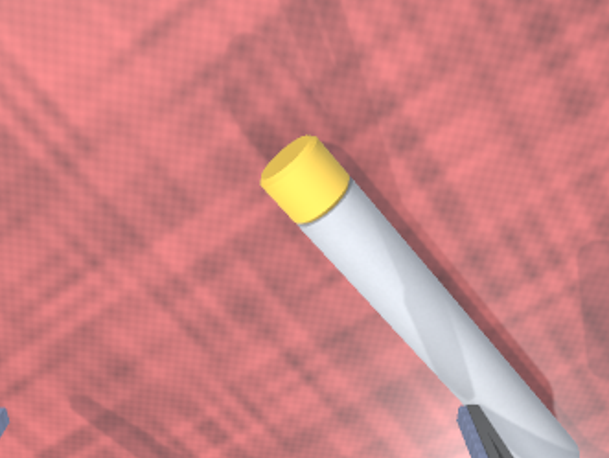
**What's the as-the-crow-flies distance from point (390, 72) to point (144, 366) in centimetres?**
Approx. 8.4 centimeters

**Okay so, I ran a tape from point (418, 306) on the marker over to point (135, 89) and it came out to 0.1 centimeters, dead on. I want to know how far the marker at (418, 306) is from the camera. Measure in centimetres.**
Approx. 10.8 centimeters

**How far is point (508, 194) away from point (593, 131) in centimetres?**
Approx. 1.9 centimeters

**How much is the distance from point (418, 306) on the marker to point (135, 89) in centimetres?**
0.1 centimeters can't be right. It looks like about 6.7 centimeters.

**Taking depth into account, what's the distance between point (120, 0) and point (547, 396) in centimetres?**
Approx. 12.6 centimeters

